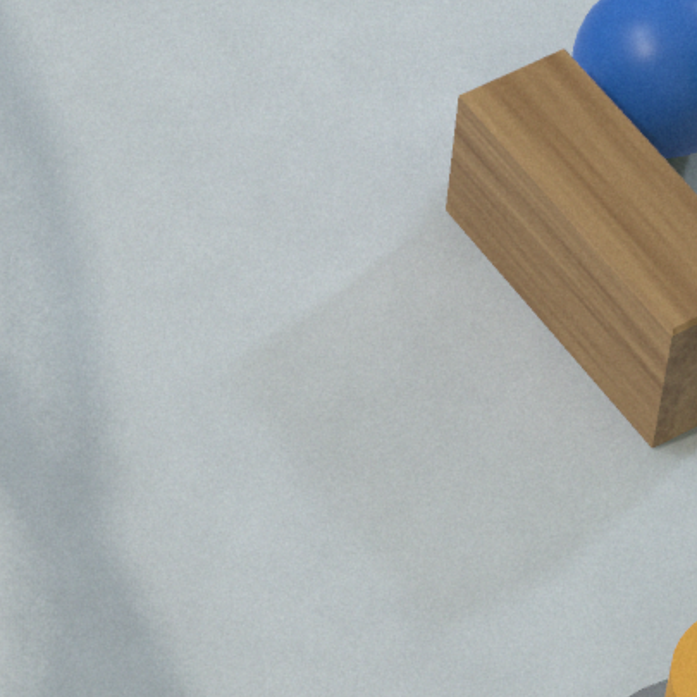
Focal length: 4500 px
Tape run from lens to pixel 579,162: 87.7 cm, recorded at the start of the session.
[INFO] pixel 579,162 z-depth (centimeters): 87.7
